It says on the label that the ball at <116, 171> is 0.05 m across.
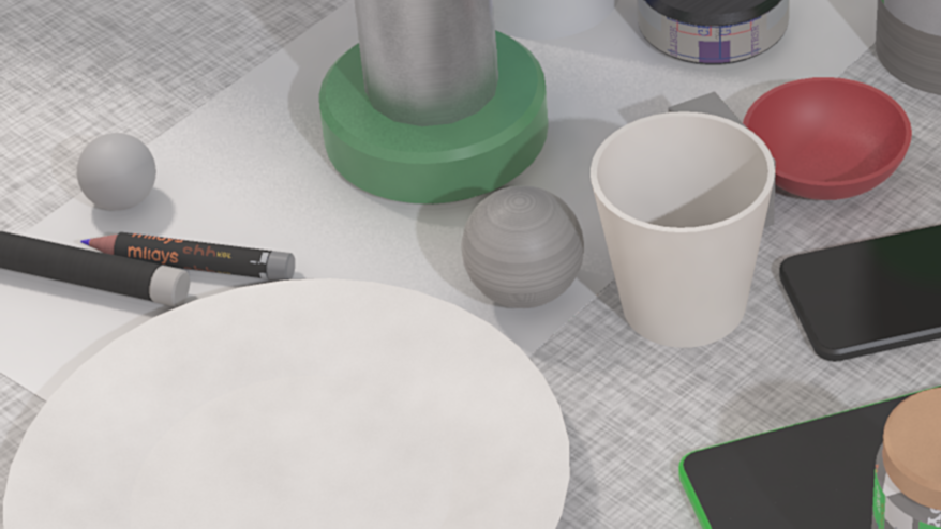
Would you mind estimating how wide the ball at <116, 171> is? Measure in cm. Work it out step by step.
True size ≈ 5.0 cm (as stated)
There's nothing to calculate: the width is 5.0 cm.
